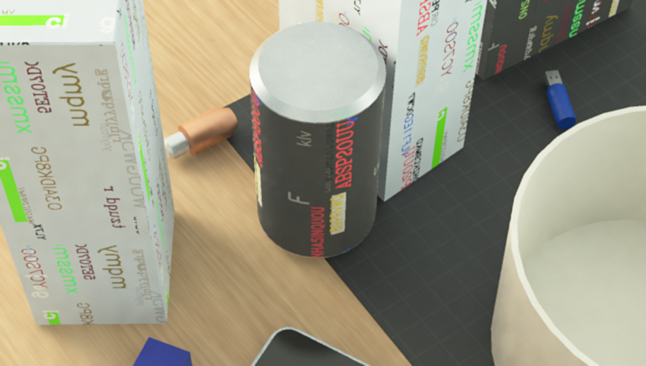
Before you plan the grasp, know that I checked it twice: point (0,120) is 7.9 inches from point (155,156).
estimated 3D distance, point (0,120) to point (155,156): 7.9 inches
